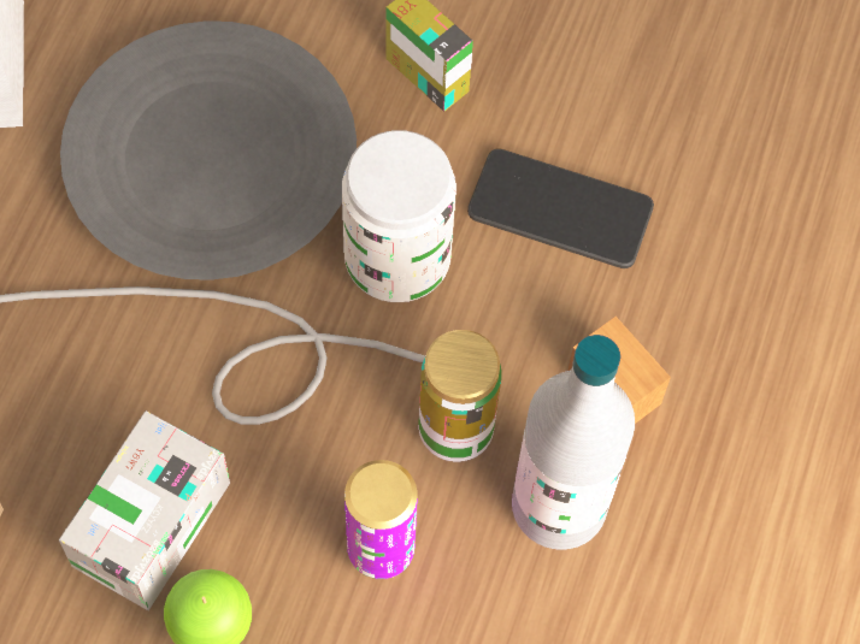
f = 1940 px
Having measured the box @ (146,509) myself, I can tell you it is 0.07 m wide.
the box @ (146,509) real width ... 0.07 m
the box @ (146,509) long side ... 0.1 m
